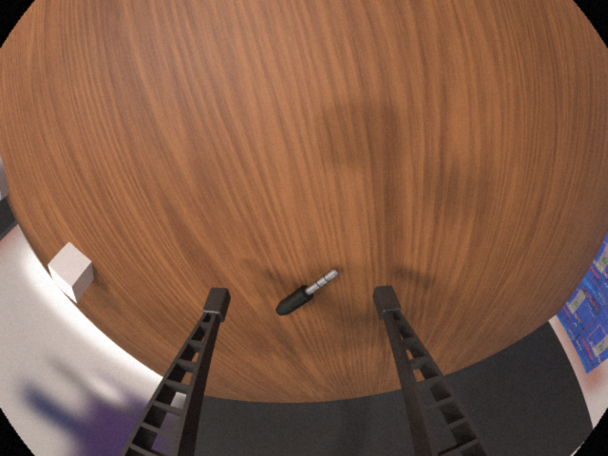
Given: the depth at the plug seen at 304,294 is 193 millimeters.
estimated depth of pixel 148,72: 97 millimeters
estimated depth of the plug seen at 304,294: 193 millimeters
